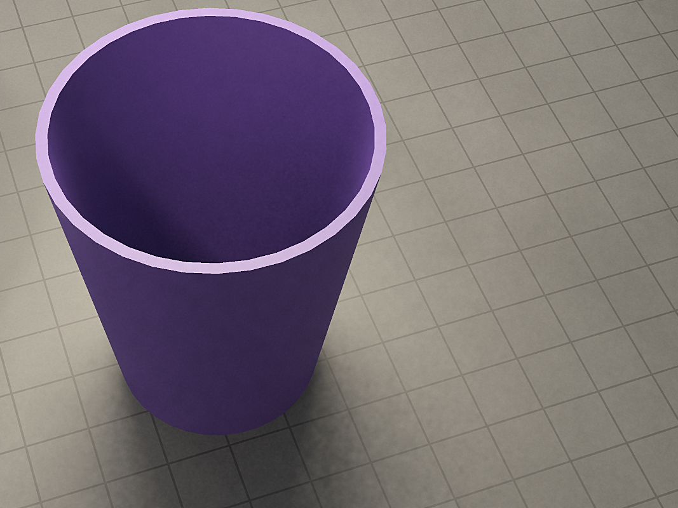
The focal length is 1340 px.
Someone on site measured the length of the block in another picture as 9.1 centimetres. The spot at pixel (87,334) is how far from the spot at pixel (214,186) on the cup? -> 6.4 centimetres
